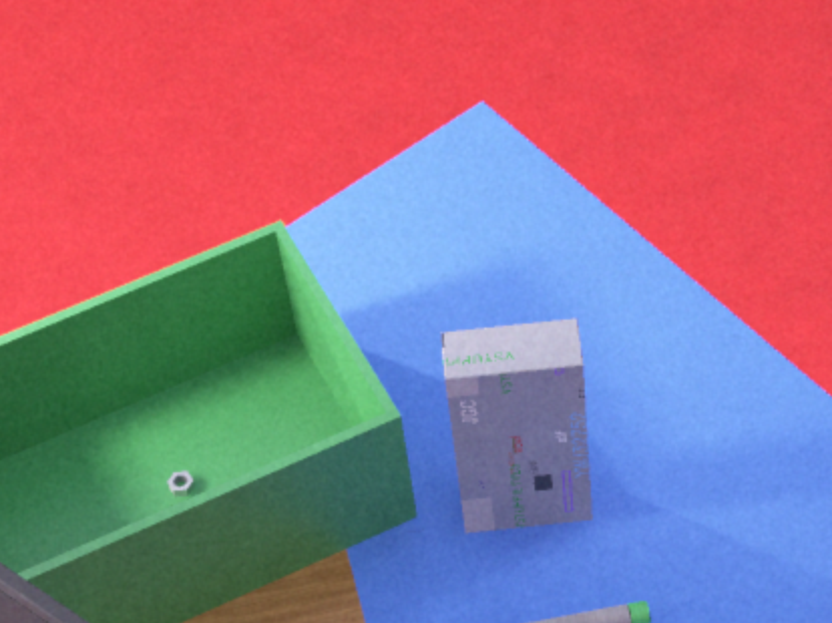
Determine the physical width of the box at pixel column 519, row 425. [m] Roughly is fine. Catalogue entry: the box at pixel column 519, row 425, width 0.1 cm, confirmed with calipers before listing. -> About 0.1 m, going by the photo. Is 0.1 cm a typo?
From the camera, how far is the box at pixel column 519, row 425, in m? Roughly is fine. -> 1.6 m.
